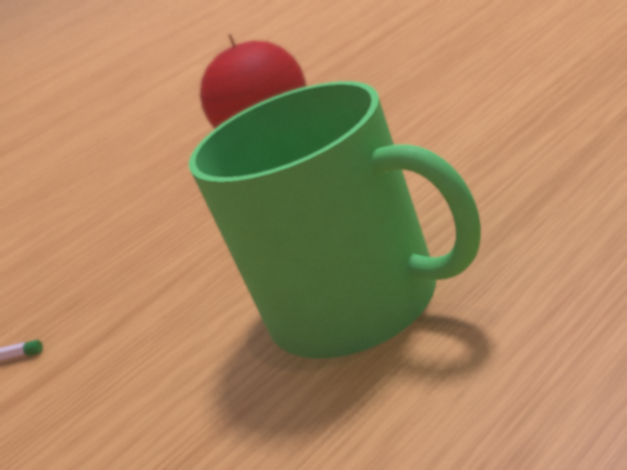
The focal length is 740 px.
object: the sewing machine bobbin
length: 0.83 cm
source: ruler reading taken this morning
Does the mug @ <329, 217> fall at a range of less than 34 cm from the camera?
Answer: Yes
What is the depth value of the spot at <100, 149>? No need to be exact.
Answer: The depth of the spot at <100, 149> is 70 cm.
